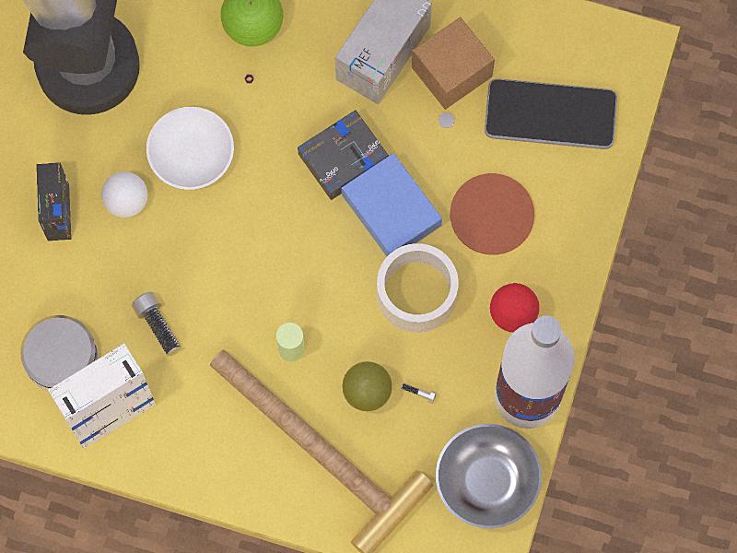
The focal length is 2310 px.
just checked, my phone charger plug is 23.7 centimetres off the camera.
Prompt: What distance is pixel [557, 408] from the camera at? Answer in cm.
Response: 262

